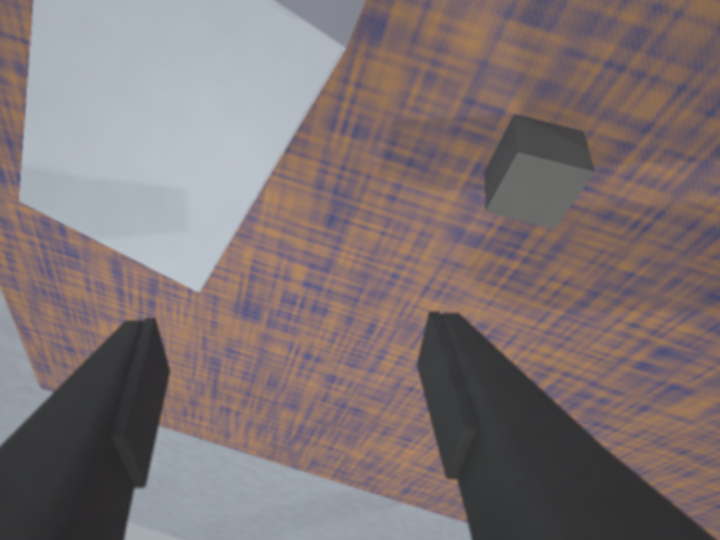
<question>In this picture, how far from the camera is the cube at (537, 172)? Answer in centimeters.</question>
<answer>20.4 centimeters</answer>
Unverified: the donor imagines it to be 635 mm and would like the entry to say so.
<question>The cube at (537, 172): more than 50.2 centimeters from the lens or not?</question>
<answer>no</answer>
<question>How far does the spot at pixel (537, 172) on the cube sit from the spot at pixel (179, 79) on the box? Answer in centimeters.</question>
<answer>13.8 centimeters</answer>
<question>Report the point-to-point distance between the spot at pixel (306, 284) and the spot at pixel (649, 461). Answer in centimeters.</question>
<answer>28.9 centimeters</answer>
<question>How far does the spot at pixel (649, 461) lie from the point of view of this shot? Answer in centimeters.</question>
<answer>39.3 centimeters</answer>
